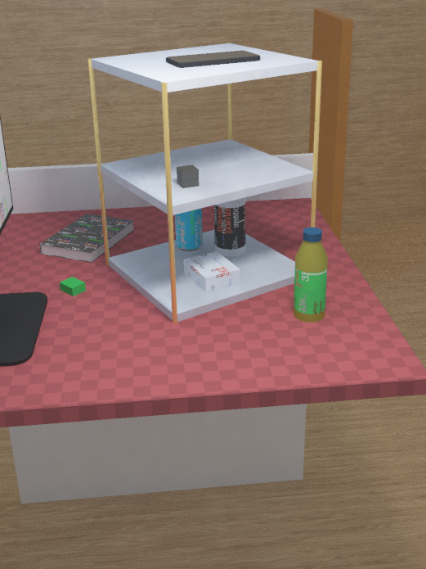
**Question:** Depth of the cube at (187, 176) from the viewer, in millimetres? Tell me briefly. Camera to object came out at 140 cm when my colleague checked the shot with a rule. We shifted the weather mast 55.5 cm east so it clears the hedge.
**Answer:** Depth: 1400 mm.

